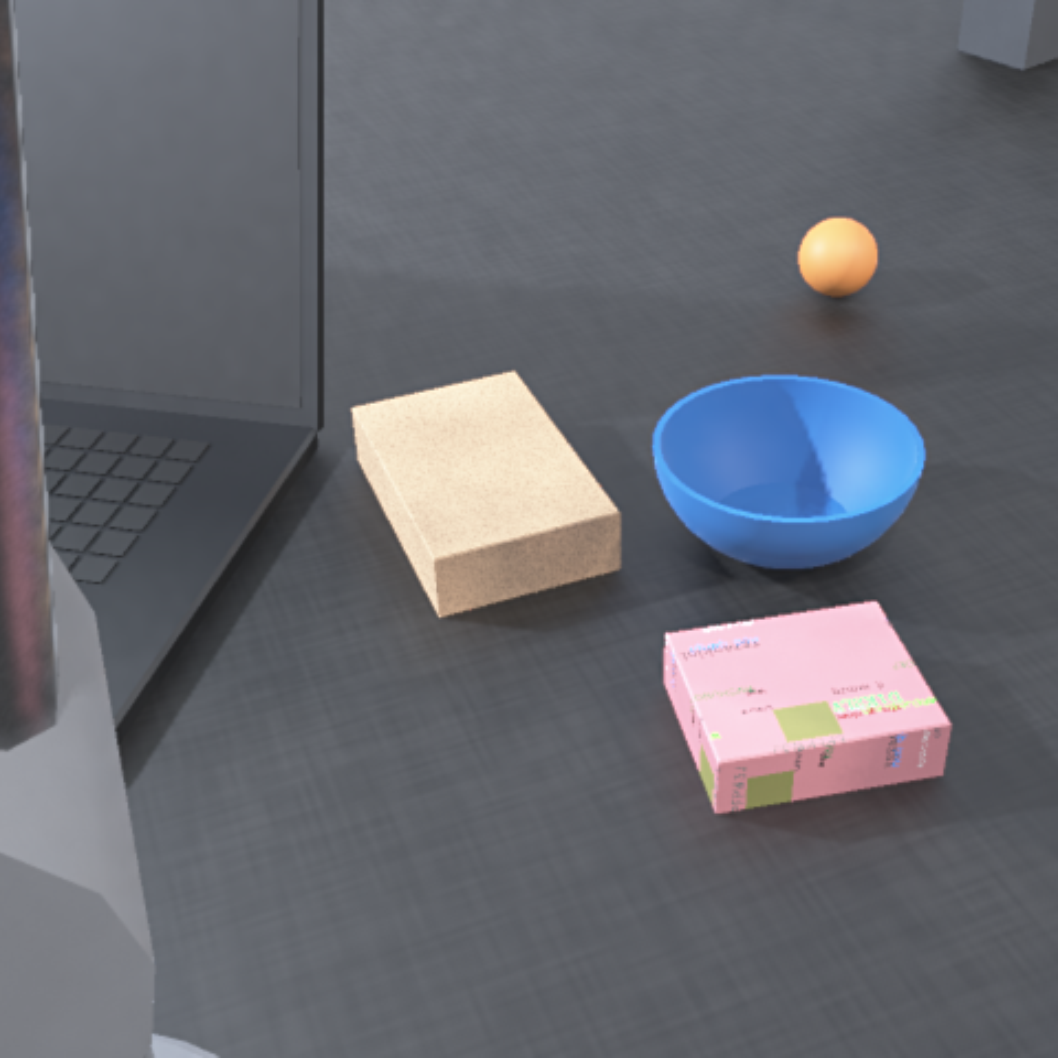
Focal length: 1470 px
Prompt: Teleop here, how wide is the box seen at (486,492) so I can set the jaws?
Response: approximately 89 millimetres

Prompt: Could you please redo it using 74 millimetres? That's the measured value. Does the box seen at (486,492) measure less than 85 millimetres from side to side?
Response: yes

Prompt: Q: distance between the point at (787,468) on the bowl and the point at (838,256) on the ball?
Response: approximately 149 millimetres

